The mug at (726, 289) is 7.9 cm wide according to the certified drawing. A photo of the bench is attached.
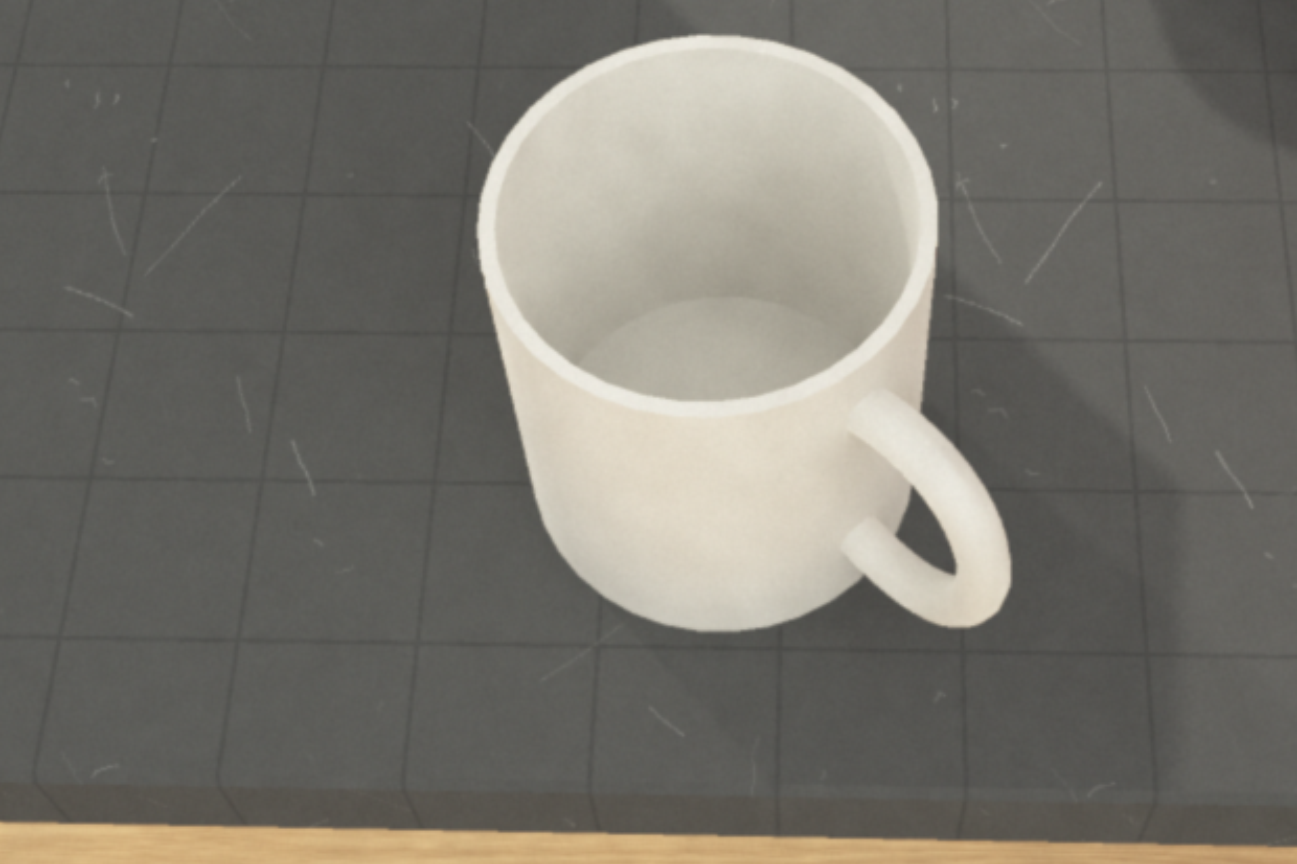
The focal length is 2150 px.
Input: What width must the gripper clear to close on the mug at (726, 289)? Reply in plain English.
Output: The span of the mug at (726, 289) from edge to edge is 7.9 cm.
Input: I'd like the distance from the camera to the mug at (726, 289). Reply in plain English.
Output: The mug at (726, 289) is at a depth of 48.2 cm.
